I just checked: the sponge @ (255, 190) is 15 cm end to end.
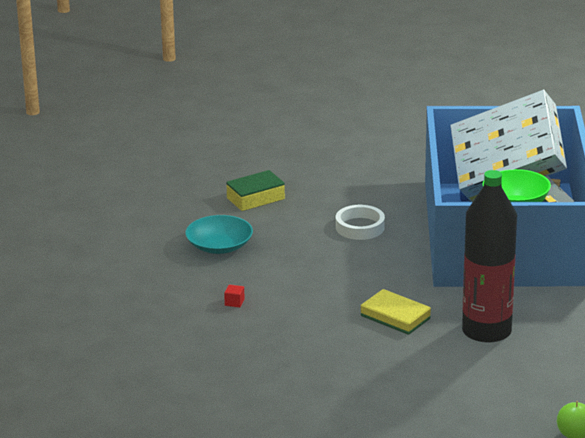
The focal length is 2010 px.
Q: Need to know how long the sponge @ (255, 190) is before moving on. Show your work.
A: Actual size ≈ 15.0 cm (your figure)
There's nothing to calculate: the length is 15.0 cm.
